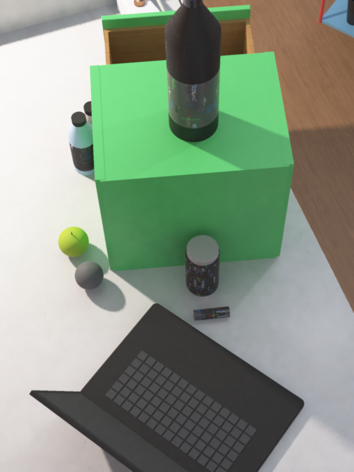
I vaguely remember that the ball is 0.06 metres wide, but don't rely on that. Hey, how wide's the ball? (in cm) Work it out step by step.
Depth ≈ 179.9 cm
Endpoints: (74, 275), (103, 275)
Apparent span = 103 - 74 = 29 px
Focal length ≈ 920 px
True span = depth · apparent span / focal length = 179.9 · 29 / 920 = 5.7 cm
